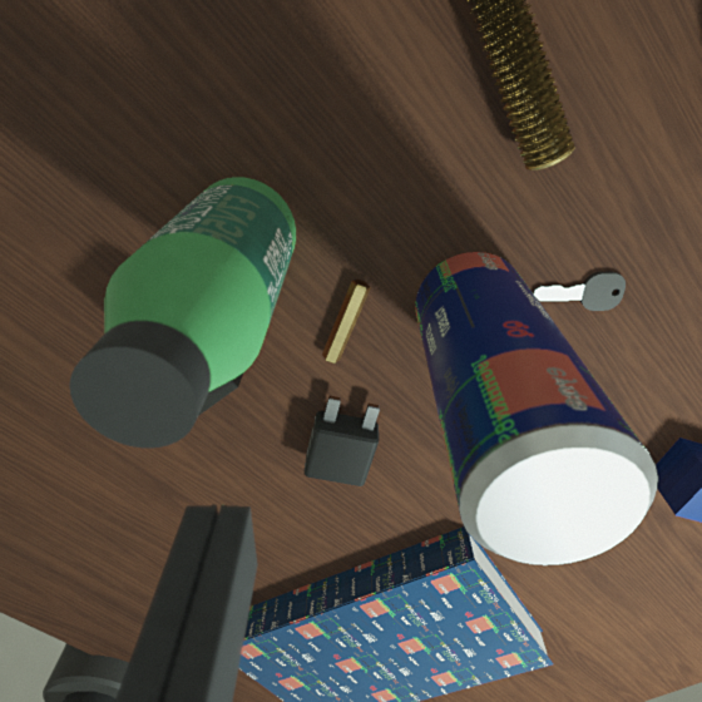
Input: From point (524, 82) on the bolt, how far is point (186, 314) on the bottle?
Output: ~146 millimeters
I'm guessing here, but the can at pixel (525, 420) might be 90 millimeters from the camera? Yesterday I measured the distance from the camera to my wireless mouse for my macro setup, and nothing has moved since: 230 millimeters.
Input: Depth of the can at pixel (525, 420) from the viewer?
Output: ~128 millimeters
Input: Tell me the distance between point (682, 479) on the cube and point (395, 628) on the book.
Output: ~213 millimeters
